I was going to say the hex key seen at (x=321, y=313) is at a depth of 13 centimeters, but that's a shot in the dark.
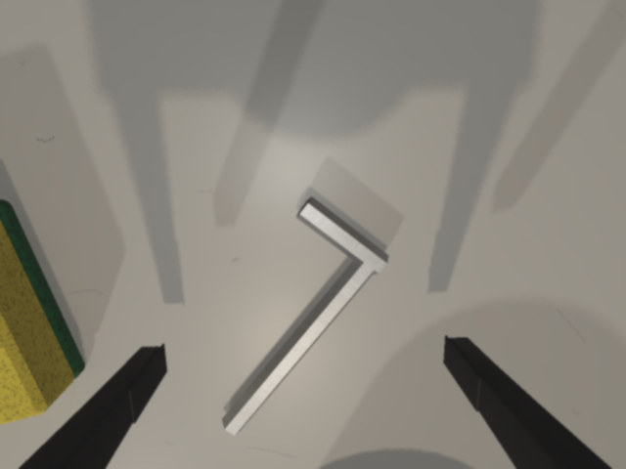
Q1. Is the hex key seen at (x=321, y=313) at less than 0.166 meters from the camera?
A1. Yep.

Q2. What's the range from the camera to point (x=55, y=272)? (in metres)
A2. 0.127 meters.

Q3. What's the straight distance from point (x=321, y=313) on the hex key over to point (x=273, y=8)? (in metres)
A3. 0.097 meters.

